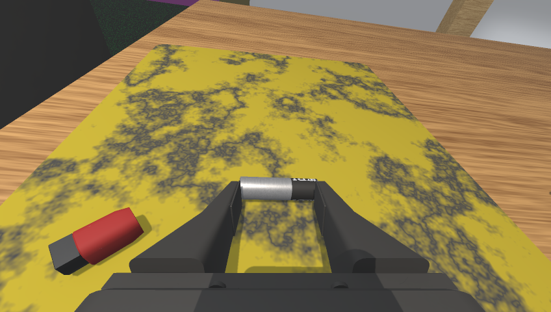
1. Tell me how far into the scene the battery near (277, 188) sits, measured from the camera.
13.3 centimeters
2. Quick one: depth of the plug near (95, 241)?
9.7 centimeters
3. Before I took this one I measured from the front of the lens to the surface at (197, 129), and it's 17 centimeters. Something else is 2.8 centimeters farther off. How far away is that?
19.8 centimeters
